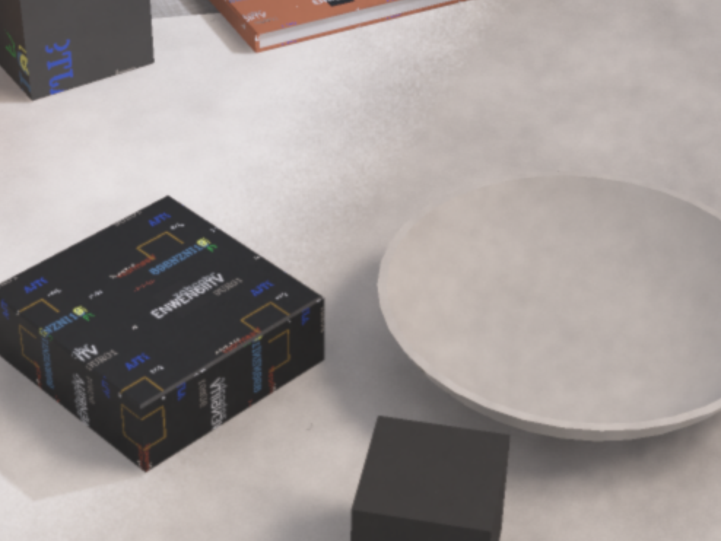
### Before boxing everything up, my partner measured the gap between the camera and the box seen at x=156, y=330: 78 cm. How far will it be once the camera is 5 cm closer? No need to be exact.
Going by the figure you gave, it's 73 cm.

